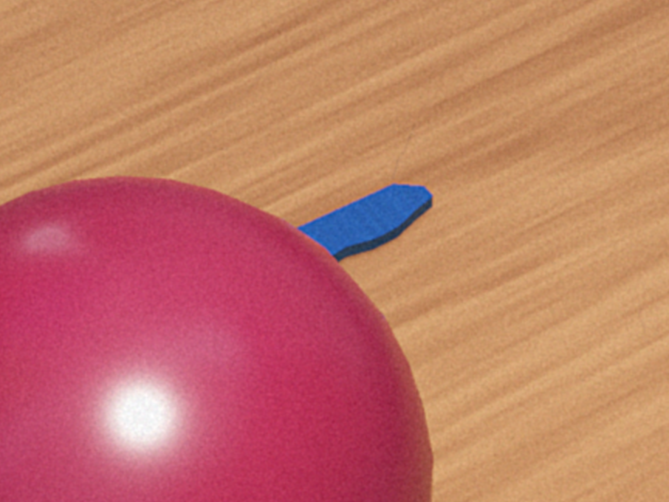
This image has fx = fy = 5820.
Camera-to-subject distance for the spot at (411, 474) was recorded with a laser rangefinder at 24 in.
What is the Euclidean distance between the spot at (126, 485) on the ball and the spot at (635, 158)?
5.2 in
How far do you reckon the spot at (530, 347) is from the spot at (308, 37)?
2.3 in
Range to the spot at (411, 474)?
24 in
